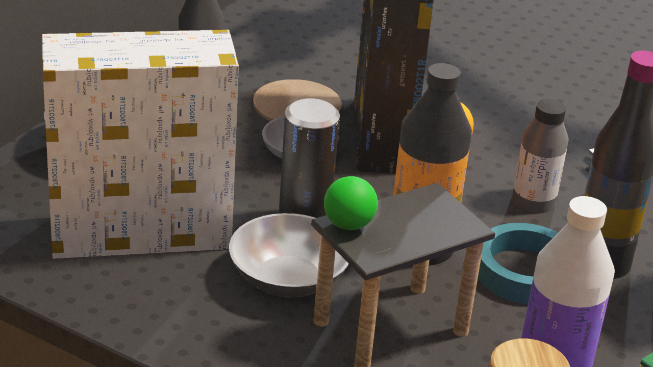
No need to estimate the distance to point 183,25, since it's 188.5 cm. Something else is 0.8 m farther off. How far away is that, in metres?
2.685
